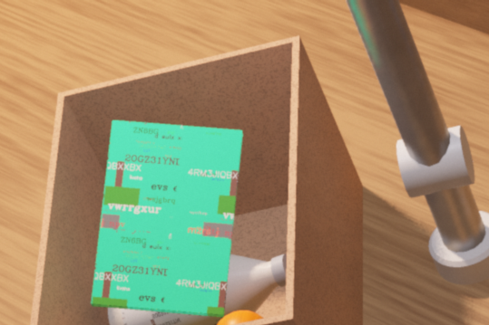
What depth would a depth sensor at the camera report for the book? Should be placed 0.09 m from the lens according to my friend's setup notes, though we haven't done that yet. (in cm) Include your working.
Real size: about 12.8 cm
Edge pixels: (102, 211), (232, 224)
Size in pixels = sqrt((232 - 102)^2 + (224 - 211)^2) = 131 px
Focal length: about 2380 px
Distance from the camera = focal length * real size / size in pixels = 2380 * 12.8 / 131 = 232.5 cm
